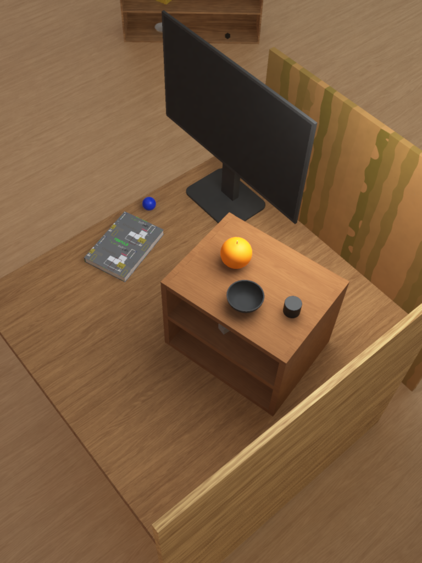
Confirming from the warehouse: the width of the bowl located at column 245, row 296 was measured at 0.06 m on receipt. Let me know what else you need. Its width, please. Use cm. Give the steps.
True size = 6.0 cm, as given
There's nothing to calculate: the width is 6.0 cm.
